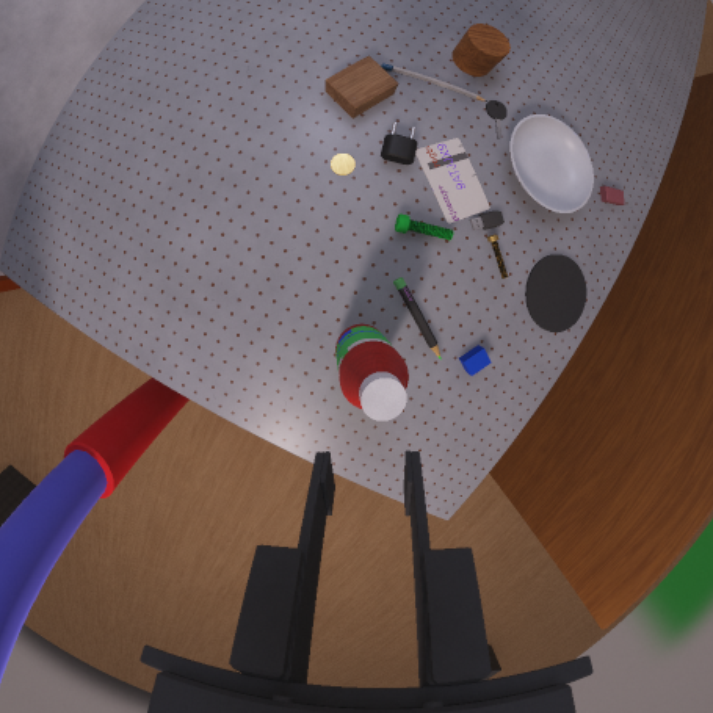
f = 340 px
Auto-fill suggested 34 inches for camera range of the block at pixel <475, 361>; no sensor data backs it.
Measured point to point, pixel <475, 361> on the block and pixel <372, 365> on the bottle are 6 inches apart.
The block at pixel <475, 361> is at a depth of 14 inches.
